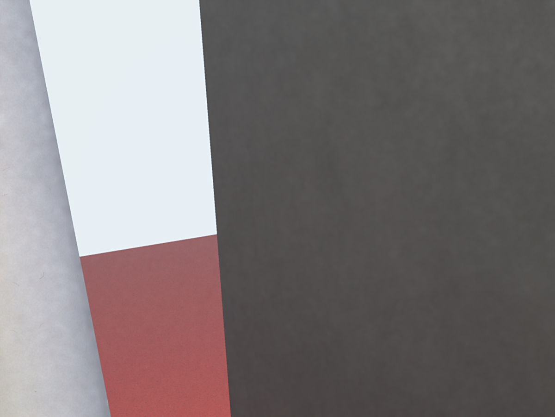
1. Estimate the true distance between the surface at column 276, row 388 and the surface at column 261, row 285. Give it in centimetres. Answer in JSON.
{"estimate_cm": 11.1}
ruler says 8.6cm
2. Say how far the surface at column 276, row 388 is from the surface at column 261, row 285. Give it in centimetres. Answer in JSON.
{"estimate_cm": 8.6}
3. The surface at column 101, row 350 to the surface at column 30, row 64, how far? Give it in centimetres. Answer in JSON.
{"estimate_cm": 244.5}
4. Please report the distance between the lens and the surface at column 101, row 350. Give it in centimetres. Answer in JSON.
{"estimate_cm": 262.3}
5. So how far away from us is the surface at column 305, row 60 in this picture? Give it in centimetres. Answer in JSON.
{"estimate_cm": 56}
